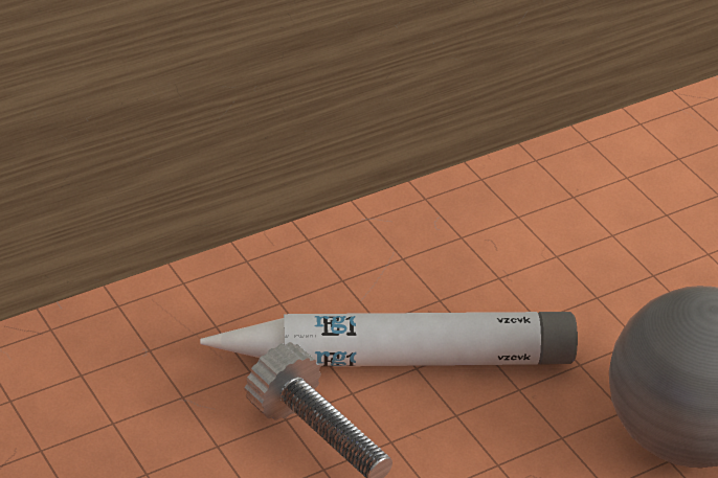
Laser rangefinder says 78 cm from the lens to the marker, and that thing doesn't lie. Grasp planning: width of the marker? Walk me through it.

Depth = 78.0 cm (given)
Edges: (388, 313), (389, 365)
Size in the image = √((389 - 388)² + (365 - 313)²) = 52 px
Focal length ≈ 1780 px
Real size = depth · size in the image / focal length = 78.0 · 52 / 1780 = 2.3 cm
